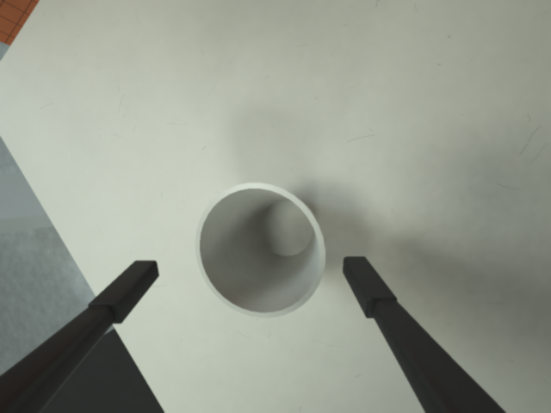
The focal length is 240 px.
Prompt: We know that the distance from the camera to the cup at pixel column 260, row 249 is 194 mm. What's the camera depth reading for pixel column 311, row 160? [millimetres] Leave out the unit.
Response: 191

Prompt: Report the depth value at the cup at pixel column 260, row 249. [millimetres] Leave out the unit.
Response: 194

